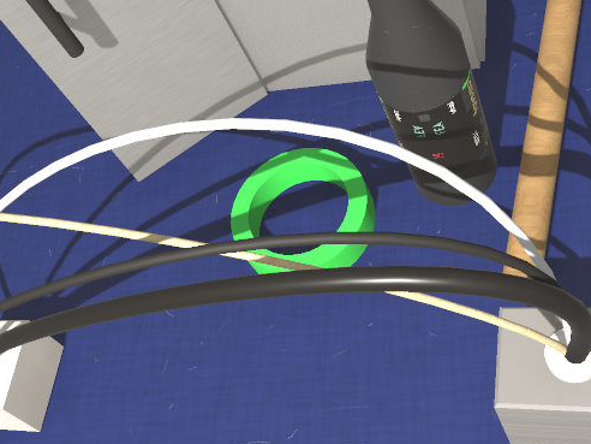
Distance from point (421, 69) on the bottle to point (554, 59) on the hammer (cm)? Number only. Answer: 16.9
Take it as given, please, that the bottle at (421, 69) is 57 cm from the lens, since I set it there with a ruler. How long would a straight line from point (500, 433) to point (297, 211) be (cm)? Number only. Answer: 22.4
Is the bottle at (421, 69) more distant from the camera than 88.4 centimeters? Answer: Nope
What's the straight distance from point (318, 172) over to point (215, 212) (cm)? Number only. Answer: 8.8
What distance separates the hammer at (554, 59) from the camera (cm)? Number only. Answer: 69.4
